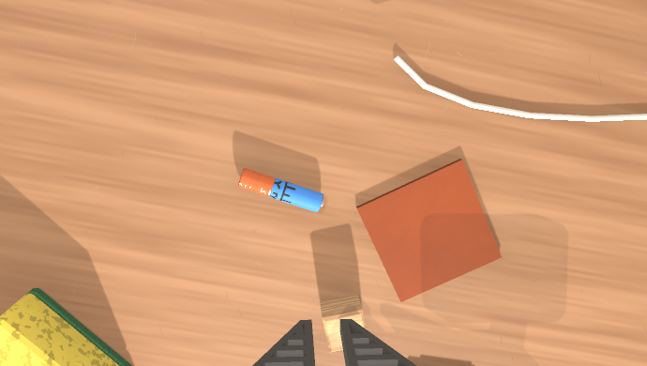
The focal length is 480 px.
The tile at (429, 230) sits 26.2 centimetres from the camera.
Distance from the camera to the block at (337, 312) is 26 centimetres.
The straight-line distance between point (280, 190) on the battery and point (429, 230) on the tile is 8.7 centimetres.
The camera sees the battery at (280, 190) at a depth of 25 centimetres.
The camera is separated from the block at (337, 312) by 26 centimetres.
